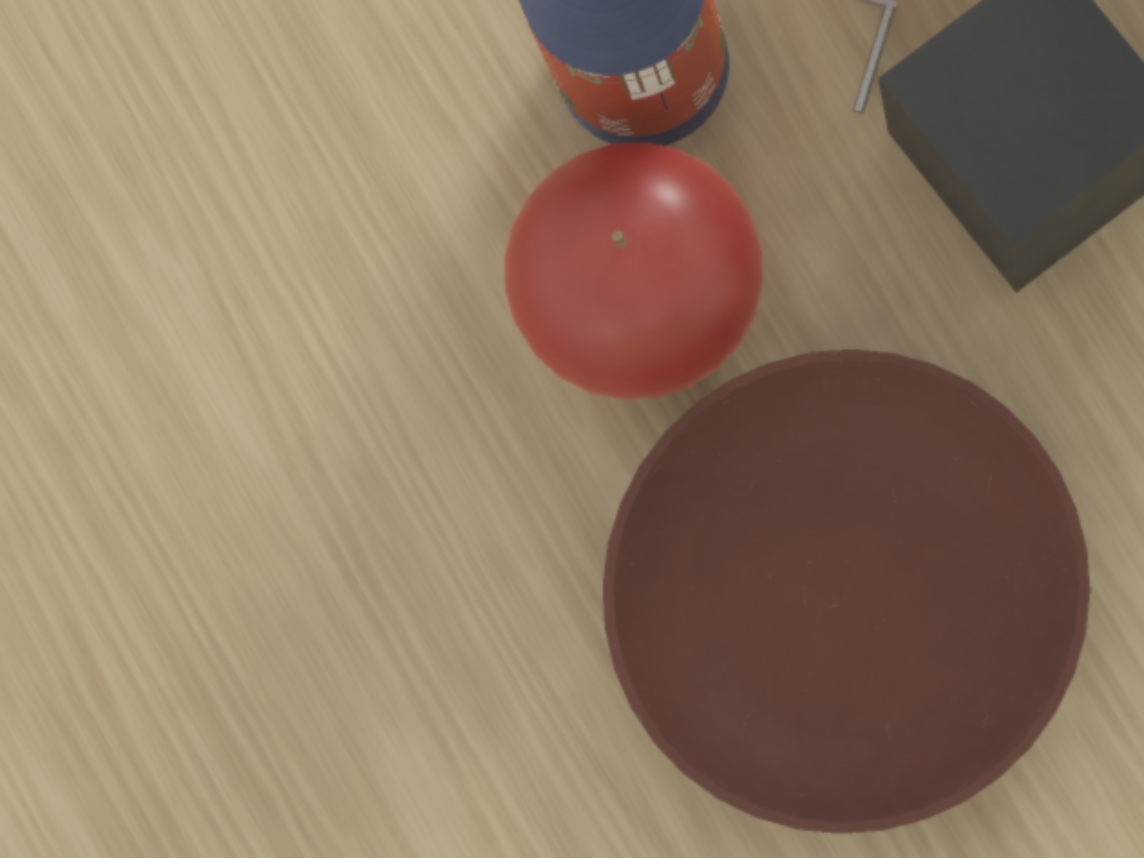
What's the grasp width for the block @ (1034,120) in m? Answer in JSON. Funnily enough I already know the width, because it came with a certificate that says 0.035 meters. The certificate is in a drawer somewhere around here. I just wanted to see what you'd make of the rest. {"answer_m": 0.035}
